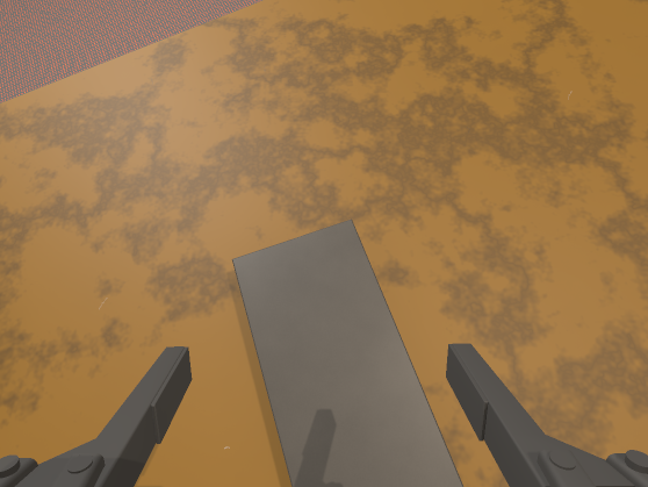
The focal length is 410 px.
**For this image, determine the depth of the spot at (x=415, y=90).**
0.355 metres

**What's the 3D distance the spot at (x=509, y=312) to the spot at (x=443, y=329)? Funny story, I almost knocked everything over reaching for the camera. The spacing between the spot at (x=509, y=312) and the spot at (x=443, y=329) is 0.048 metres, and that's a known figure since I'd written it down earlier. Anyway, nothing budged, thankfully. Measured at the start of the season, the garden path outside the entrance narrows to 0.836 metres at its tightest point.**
0.048 metres

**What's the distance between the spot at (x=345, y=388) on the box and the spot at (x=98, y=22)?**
1.905 metres

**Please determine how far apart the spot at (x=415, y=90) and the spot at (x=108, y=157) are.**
0.286 metres

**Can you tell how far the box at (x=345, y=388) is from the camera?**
0.257 metres

